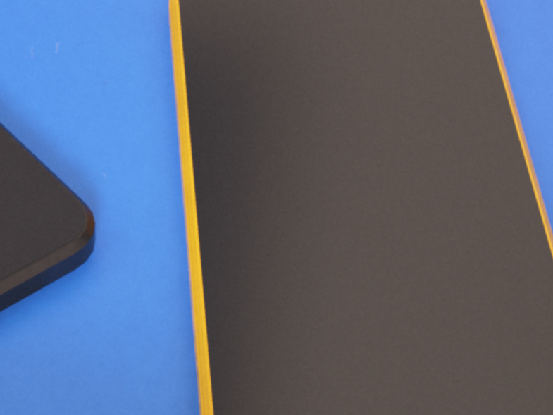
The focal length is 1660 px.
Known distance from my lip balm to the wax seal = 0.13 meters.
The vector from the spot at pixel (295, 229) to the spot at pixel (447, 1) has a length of 0.09 meters.
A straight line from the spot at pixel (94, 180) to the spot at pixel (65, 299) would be 0.03 meters long.
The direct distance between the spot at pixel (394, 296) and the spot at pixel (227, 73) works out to 0.07 meters.
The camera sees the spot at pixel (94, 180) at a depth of 0.36 meters.
